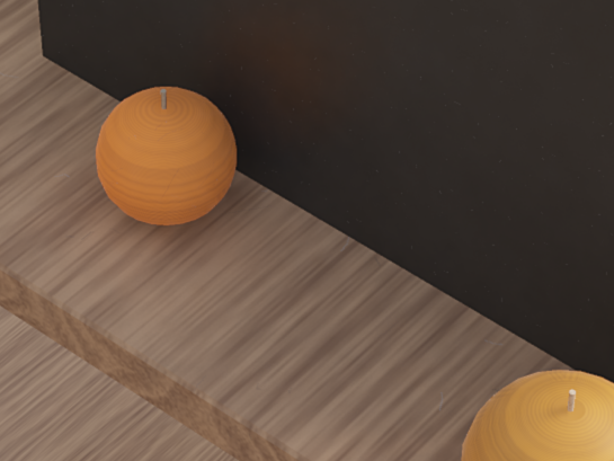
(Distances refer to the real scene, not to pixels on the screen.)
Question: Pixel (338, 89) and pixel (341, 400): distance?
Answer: approx. 137 millimetres

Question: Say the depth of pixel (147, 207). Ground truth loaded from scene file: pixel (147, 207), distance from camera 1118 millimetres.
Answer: 1118 millimetres

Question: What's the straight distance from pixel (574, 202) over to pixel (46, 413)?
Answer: approx. 997 millimetres

